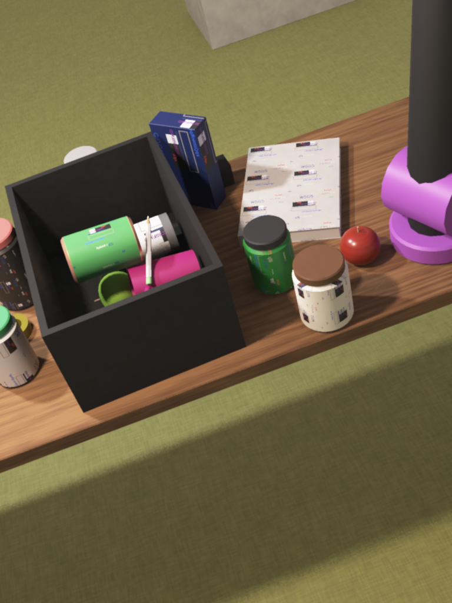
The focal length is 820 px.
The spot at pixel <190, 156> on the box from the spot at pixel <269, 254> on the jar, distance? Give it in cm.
about 28 centimeters
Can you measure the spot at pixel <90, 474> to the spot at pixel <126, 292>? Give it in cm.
about 86.6 centimeters
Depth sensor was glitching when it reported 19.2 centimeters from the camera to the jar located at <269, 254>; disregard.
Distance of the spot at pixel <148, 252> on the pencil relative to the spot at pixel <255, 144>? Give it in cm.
about 168.6 centimeters
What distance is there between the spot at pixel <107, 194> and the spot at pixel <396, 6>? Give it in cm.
about 231.9 centimeters
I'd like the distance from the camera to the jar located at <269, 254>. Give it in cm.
about 122.1 centimeters
